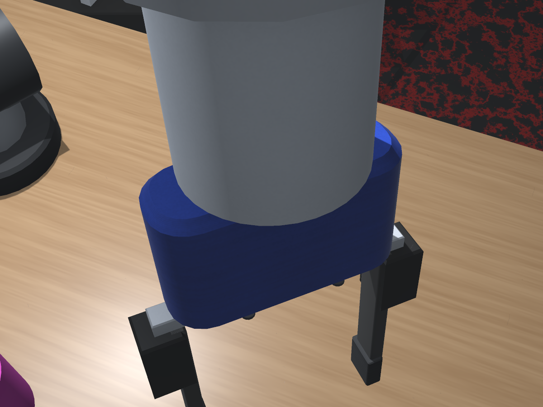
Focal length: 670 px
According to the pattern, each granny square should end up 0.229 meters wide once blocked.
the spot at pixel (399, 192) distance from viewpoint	0.687 meters
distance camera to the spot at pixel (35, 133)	0.671 meters
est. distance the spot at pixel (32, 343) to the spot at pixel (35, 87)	0.233 meters
